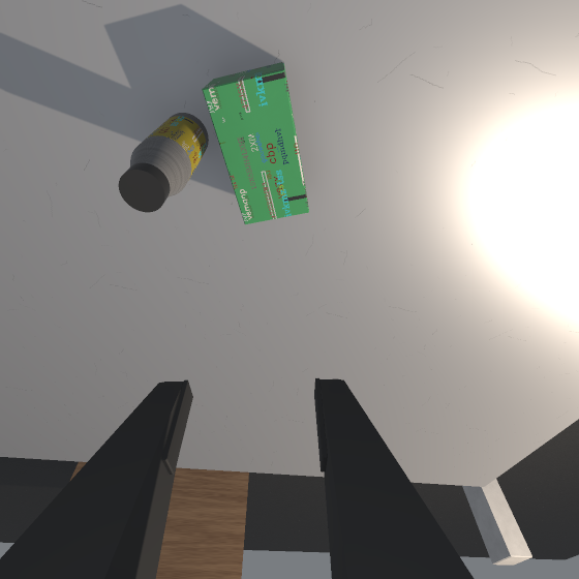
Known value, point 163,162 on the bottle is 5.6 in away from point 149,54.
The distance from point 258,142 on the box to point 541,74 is 11.5 in.
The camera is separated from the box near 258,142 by 12.1 in.
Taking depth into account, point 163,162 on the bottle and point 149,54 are 5.6 in apart.
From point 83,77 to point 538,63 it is 17.6 in.
